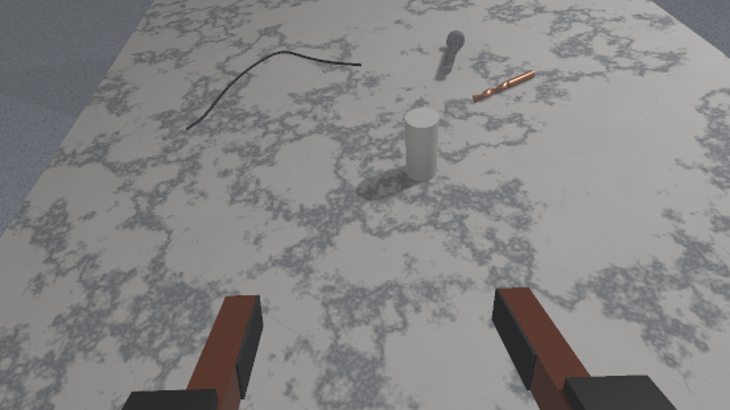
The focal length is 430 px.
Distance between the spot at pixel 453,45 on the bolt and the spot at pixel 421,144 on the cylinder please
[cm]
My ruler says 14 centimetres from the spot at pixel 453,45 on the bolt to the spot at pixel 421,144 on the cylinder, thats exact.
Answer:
14 centimetres
